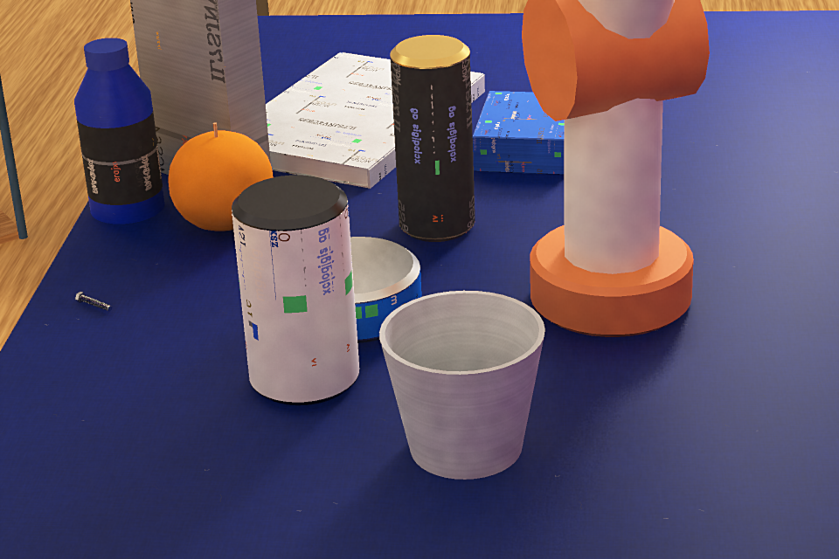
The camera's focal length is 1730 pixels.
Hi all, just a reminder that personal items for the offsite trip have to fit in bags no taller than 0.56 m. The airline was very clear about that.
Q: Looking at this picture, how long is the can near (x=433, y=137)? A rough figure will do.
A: 0.14 m
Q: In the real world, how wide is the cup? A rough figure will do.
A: 0.08 m
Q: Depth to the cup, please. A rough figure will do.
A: 0.91 m
